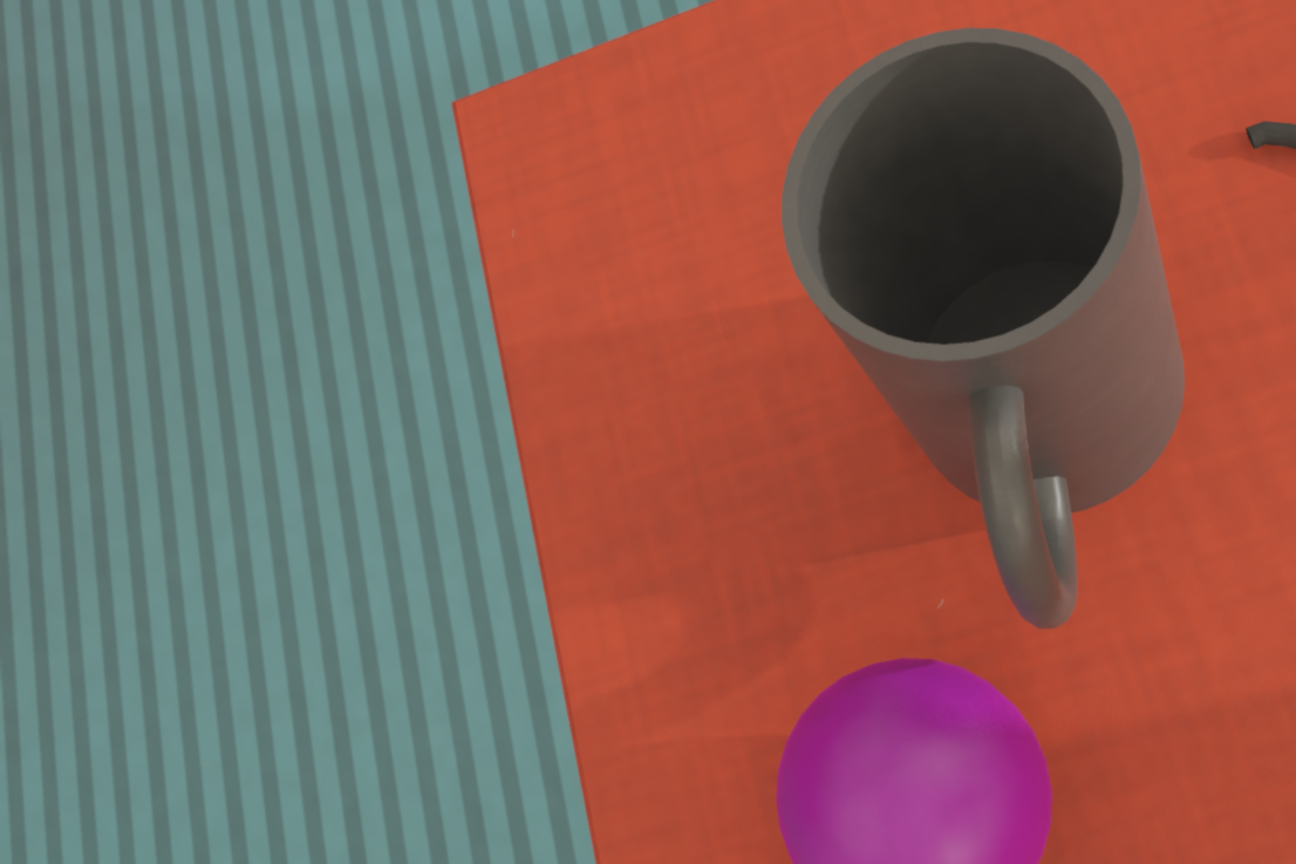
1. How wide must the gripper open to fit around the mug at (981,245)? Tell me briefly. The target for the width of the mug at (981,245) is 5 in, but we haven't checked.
The true width of the mug at (981,245) is 2.5 in.
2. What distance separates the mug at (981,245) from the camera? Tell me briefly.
The camera sees the mug at (981,245) at a depth of 15.8 in.
